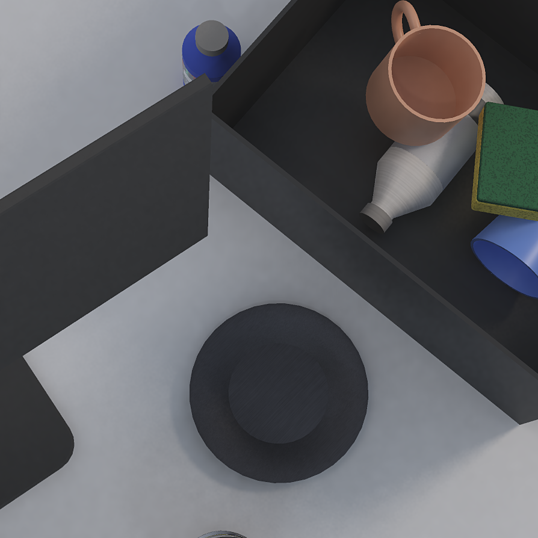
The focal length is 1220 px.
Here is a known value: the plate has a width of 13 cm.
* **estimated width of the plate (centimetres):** 13
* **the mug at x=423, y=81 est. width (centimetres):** 7
